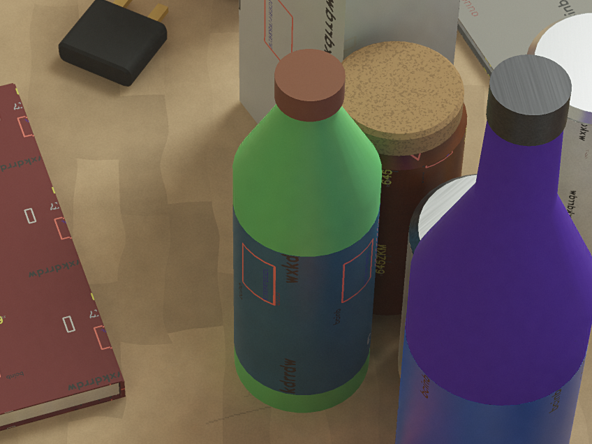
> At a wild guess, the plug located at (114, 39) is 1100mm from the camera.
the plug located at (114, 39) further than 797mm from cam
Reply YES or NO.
YES.
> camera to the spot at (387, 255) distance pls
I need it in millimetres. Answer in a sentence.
The scene depth at the spot at (387, 255) is 1115mm.
